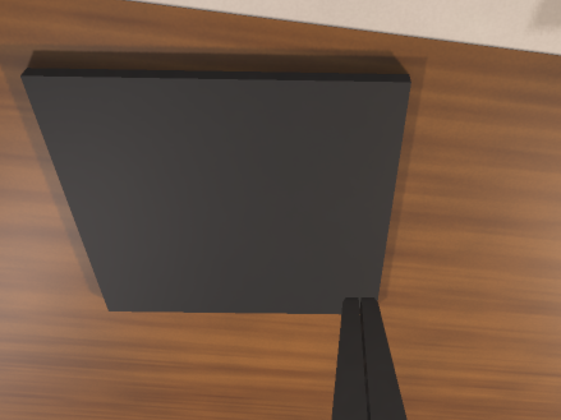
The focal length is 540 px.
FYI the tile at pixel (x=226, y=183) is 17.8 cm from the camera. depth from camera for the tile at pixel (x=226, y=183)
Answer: 17.8 cm
